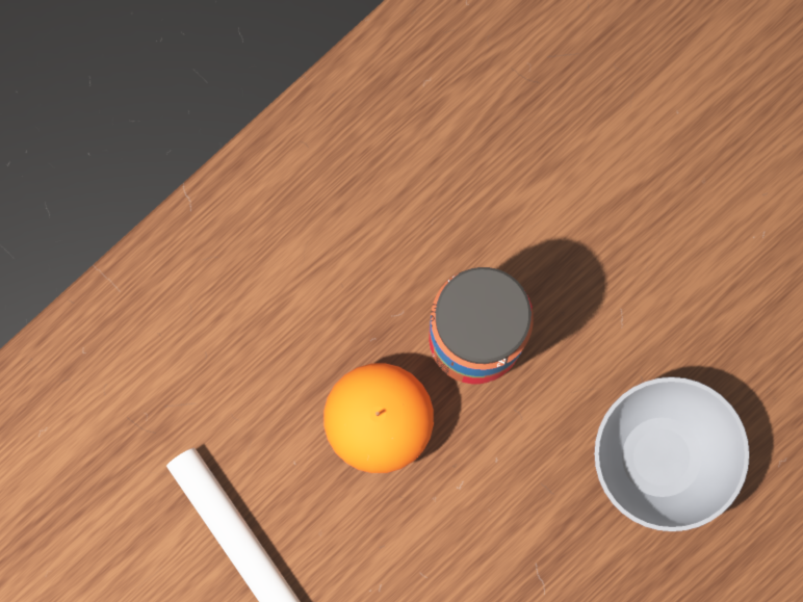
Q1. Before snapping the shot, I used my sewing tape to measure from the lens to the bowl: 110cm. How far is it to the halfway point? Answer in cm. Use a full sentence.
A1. Going by the figure you gave, it's 55 cm.

